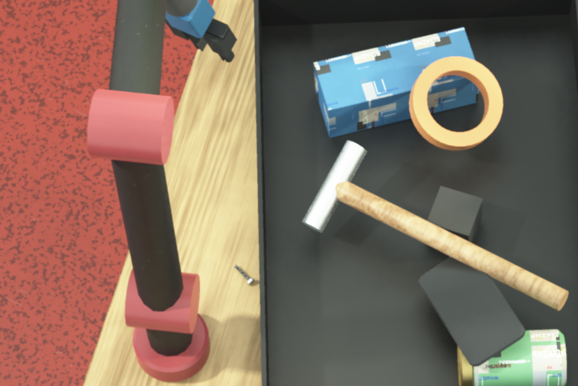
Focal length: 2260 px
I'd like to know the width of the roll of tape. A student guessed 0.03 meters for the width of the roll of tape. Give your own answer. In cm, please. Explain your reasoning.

Distance from the camera ≈ 269.1 cm
Endpoints: (420, 75), (491, 132)
Apparent size = sqrt((491 - 420)^2 + (132 - 75)^2) = 91 px
True size = distance from the camera * apparent size / focal length = 269.1 * 91 / 2260 = 10.8 cm
